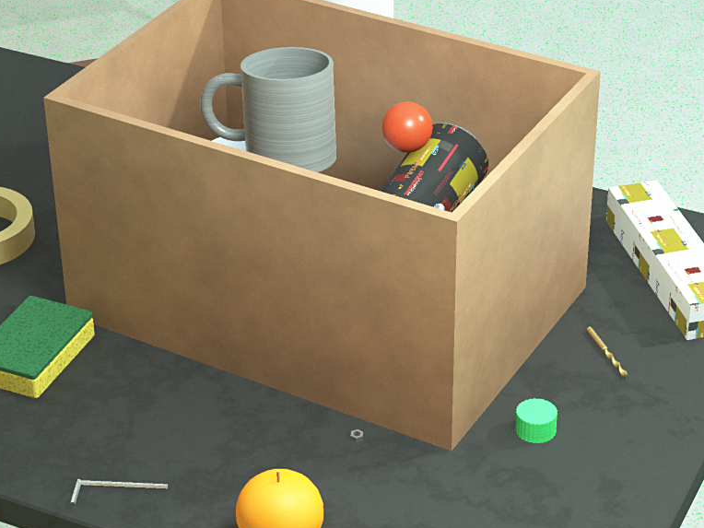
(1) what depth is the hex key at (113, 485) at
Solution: 5.1 feet
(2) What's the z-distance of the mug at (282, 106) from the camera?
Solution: 5.3 feet
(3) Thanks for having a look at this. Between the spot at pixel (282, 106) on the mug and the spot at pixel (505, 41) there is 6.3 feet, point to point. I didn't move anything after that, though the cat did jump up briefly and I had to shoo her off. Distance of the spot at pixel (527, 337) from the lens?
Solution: 5.5 feet
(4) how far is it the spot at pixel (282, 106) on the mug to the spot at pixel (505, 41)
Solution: 6.3 feet
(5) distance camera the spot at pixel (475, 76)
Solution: 5.6 feet
